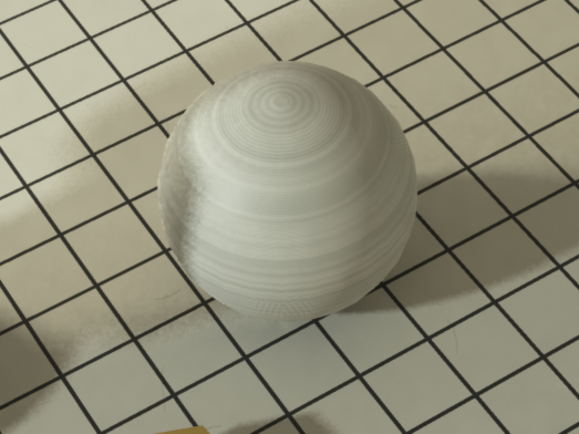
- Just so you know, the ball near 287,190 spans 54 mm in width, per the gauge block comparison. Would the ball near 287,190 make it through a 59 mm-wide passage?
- Yes.
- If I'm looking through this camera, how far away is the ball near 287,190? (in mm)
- Approximately 371 mm.
